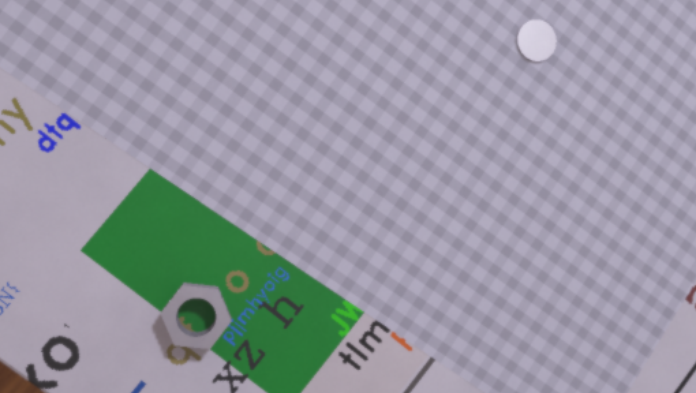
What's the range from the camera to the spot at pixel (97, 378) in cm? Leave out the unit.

38.6

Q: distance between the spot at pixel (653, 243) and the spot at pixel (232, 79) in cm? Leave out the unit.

27.4

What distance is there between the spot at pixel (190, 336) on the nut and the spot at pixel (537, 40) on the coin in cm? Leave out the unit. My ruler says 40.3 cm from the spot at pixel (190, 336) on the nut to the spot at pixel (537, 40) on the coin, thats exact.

40.3

